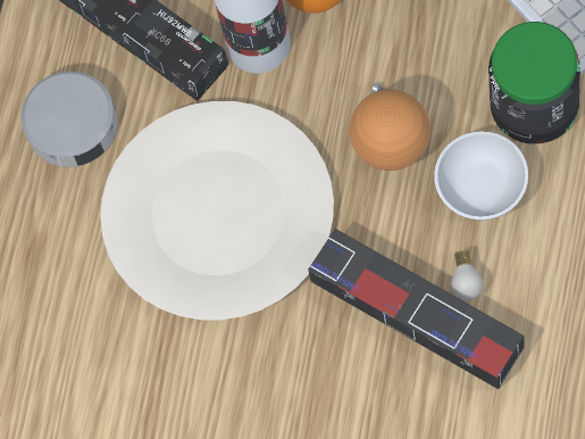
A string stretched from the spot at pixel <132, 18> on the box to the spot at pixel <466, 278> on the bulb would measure 0.4 m.
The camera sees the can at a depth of 2.48 m.
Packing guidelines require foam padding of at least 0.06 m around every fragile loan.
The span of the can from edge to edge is 0.08 m.
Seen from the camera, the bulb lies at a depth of 2.43 m.
